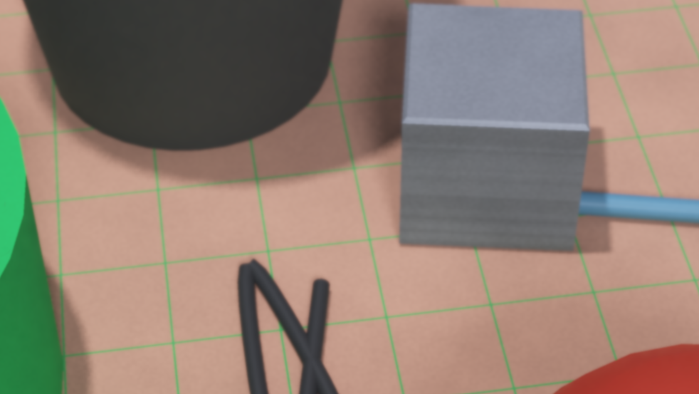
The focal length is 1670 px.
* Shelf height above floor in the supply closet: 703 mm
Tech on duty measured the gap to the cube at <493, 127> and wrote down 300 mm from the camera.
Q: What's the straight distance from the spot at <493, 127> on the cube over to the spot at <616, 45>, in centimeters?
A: Straight line: 7.6cm.
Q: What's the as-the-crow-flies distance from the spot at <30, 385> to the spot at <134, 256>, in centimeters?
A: I get 5.1cm.
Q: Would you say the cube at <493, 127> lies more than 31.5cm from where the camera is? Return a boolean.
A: false
